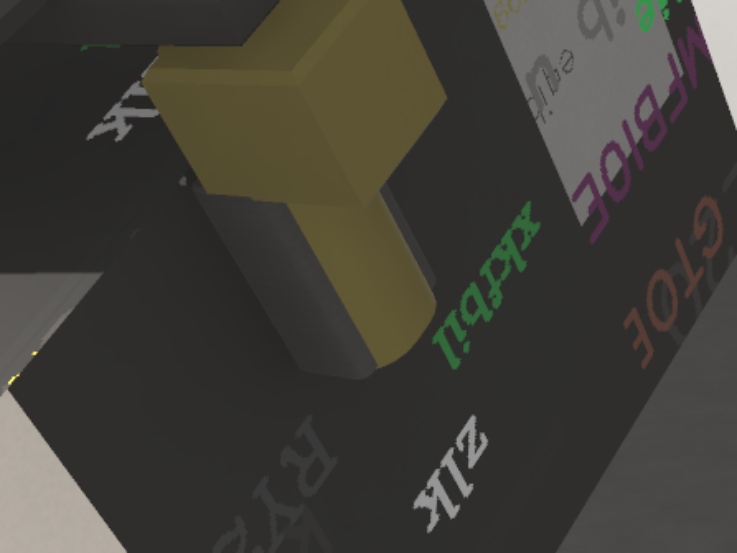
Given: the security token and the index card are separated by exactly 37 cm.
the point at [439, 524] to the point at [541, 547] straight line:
2.5 cm
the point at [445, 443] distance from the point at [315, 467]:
2.5 cm
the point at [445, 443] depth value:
24.5 cm
